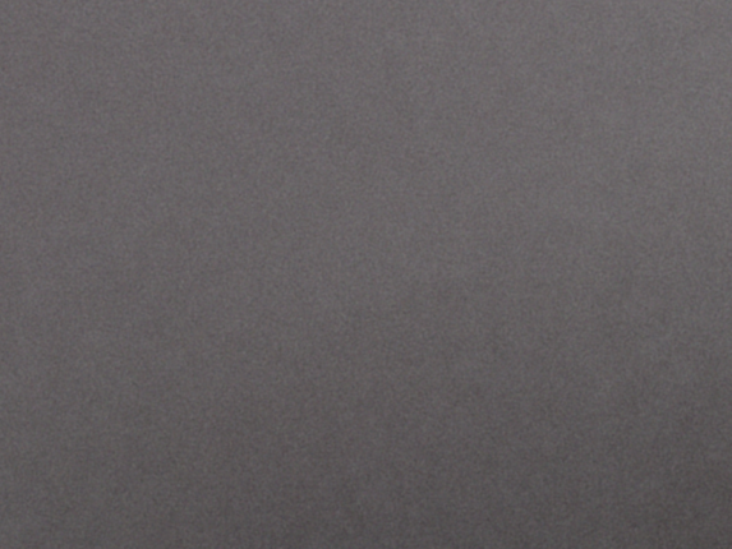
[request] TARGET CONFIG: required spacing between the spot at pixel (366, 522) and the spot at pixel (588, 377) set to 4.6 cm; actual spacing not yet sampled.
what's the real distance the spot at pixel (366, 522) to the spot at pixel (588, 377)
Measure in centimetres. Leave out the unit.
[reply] 4.3
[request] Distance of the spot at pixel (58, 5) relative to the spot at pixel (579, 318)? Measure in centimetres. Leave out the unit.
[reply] 11.3
